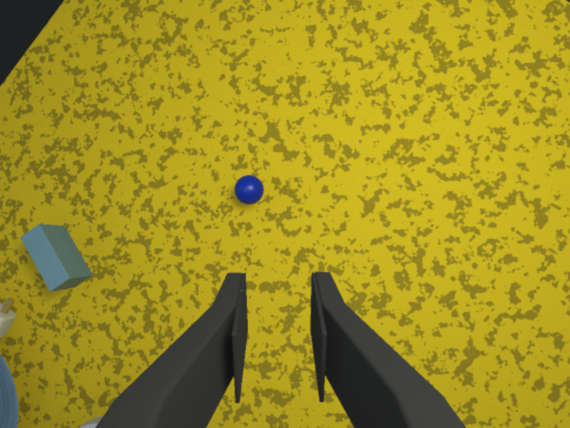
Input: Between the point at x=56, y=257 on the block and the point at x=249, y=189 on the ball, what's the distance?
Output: Roughly 20.3 centimetres.
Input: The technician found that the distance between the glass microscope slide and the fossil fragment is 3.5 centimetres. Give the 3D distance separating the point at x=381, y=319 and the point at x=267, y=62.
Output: I get 28.8 centimetres.
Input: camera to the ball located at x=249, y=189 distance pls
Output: Maybe 38.2 centimetres.
